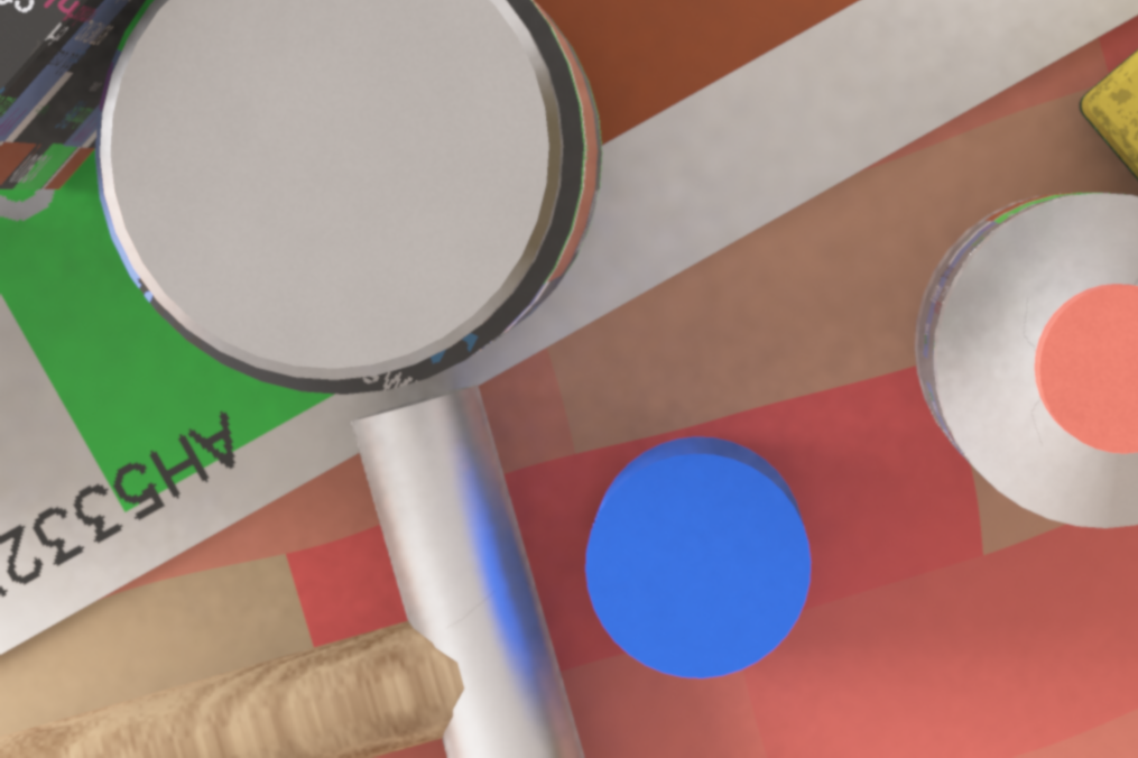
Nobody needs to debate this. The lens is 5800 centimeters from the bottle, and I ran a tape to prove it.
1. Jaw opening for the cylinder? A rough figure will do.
4 centimeters.
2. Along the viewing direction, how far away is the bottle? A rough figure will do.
I think there's been a mix-up: it looks like 76 centimeters, not 5800 centimeters.
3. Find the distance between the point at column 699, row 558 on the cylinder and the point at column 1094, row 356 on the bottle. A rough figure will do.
11 centimeters.
